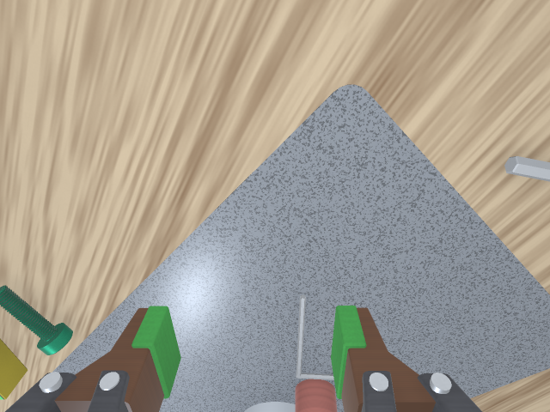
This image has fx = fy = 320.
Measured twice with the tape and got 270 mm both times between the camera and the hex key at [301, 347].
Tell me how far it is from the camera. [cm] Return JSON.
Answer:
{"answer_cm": 27}
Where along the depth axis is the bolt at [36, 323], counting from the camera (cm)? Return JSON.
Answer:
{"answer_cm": 25.9}
